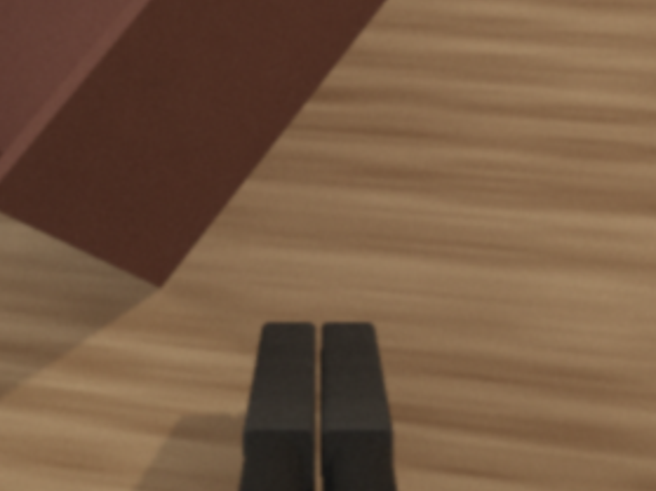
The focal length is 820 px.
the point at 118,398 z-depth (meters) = 0.174
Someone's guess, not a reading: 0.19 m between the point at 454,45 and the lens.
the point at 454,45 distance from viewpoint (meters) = 0.181
